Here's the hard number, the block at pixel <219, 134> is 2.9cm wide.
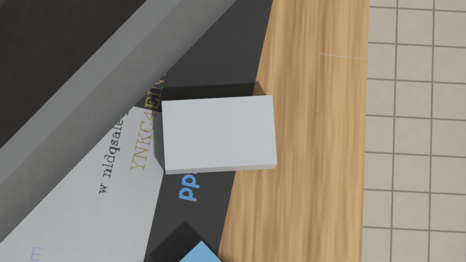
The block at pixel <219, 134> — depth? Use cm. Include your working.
Physical span = 2.9 cm (your figure)
Opposite edges: (217, 98), (221, 171)
Span in the image = √((221 - 217)² + (171 - 98)²) = 73 px
Focal length ≈ 1370 px
Depth = focal length · physical span / span in the image = 1370 · 2.9 / 73 = 54.4 cm
